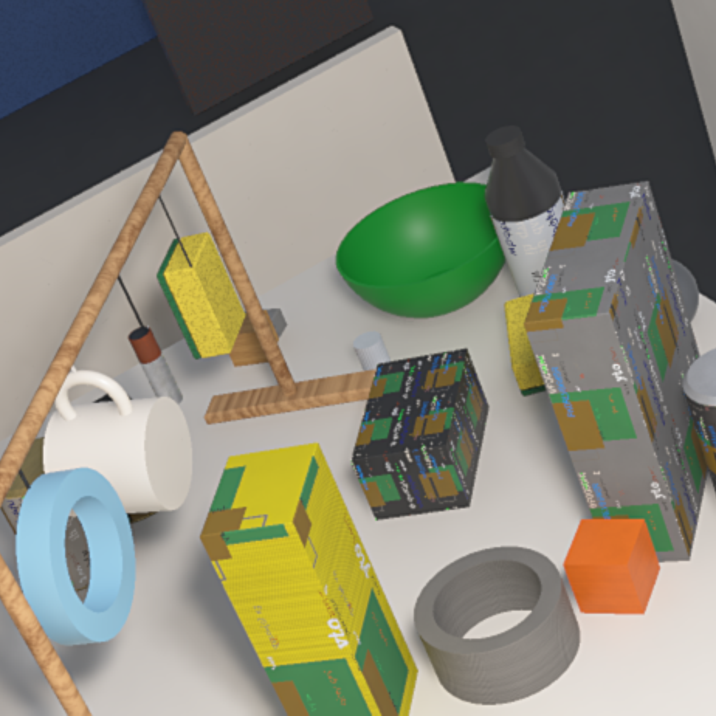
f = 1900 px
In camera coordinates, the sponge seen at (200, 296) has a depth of 1.514 m.
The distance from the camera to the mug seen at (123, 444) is 1.294 m.
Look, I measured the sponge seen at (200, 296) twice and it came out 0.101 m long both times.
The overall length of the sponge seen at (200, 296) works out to 0.101 m.
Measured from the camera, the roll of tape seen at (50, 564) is 1.189 m away.
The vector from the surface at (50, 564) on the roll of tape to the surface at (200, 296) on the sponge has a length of 0.385 m.
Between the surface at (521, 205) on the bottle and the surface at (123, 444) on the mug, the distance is 0.449 m.
